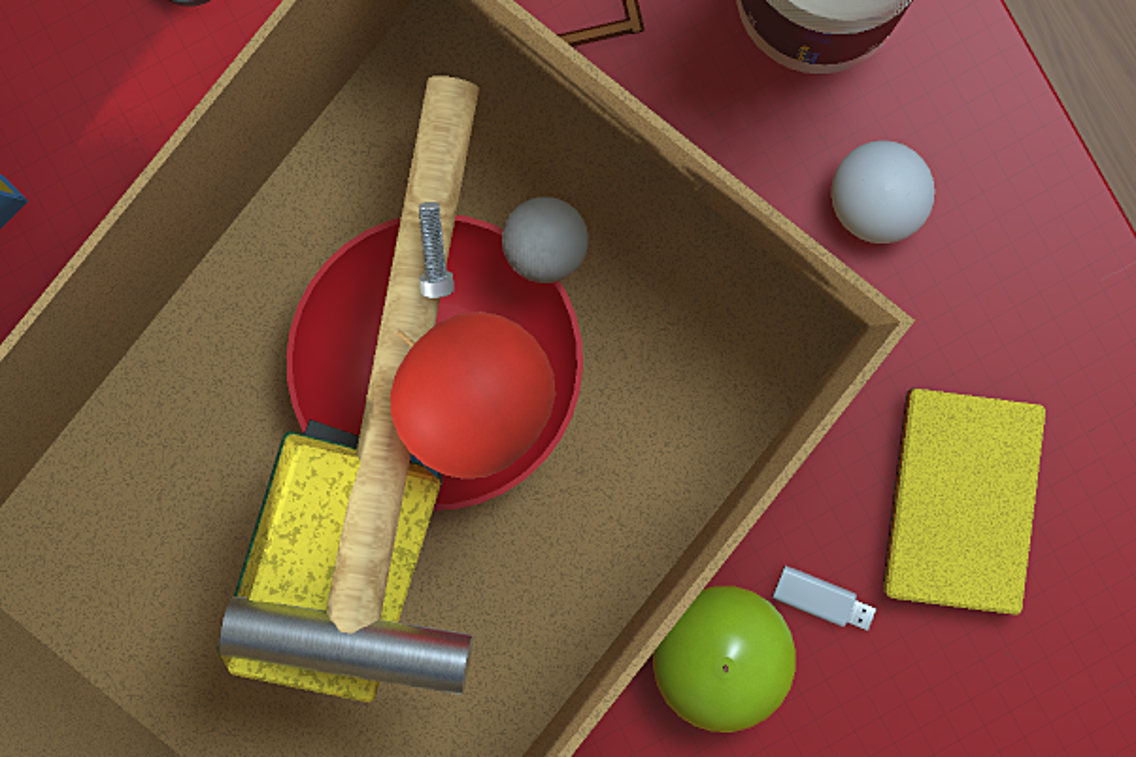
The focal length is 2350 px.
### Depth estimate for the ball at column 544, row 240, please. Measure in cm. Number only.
114.5

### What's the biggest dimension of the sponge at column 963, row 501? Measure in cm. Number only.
10.6

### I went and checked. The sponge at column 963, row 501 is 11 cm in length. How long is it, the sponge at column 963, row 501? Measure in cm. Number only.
11

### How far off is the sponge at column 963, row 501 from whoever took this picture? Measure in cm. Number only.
124.3

